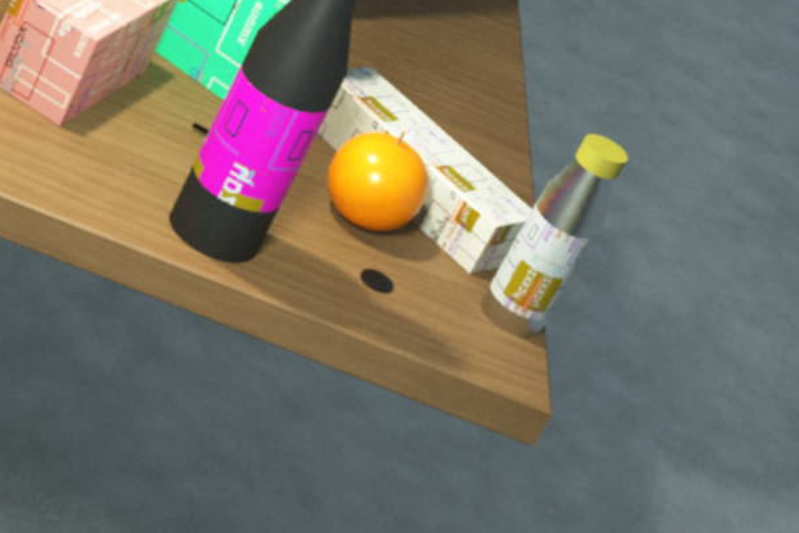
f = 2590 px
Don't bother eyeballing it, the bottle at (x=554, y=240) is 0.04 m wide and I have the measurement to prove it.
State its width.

0.04 m

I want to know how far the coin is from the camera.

1.55 m

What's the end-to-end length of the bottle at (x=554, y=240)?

0.13 m

